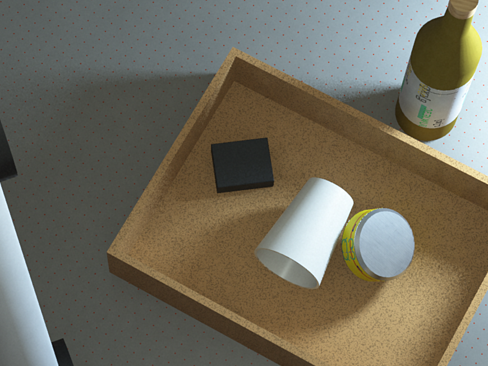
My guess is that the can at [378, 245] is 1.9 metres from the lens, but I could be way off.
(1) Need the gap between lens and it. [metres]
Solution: 1.93
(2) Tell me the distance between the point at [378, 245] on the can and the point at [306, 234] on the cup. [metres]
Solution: 0.09
